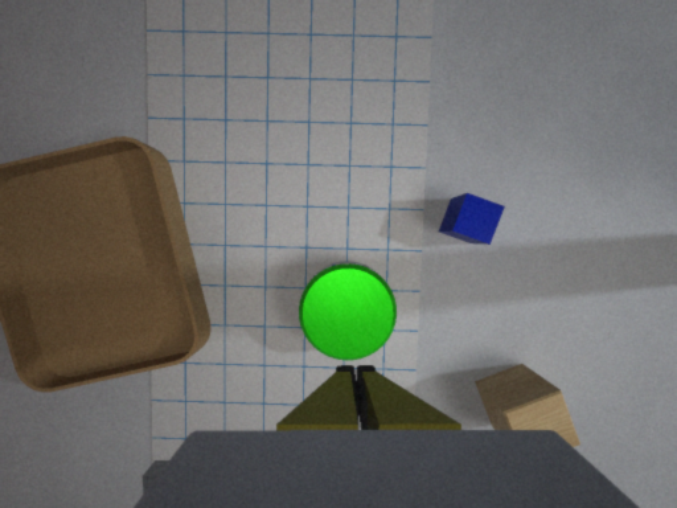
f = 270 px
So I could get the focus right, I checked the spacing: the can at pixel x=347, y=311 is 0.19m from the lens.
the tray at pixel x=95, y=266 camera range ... 0.216m.
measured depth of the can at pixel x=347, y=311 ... 0.19m.
